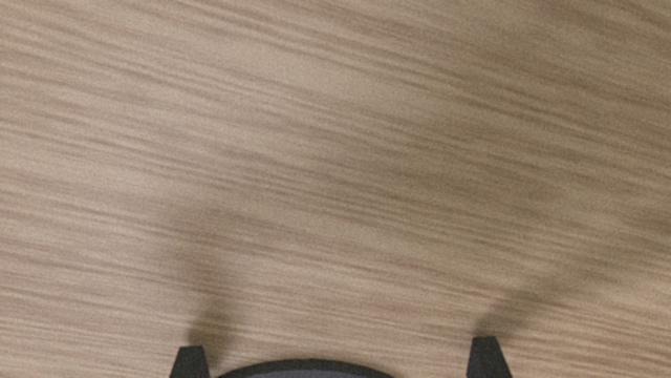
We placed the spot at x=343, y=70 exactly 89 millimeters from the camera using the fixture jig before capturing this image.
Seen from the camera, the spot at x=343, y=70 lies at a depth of 89 millimeters.
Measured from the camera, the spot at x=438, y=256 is 116 millimeters away.
